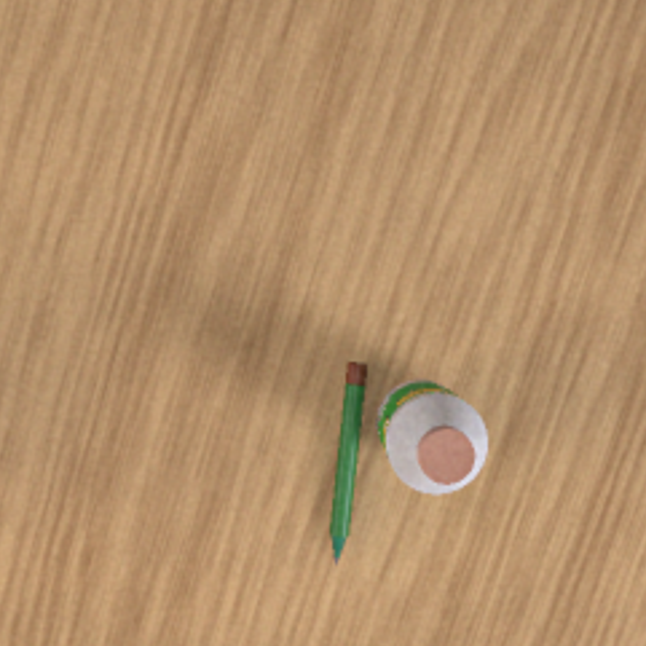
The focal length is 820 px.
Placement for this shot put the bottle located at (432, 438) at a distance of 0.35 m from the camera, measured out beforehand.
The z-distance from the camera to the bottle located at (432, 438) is 0.35 m.
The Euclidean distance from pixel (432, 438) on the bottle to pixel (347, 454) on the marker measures 0.1 m.
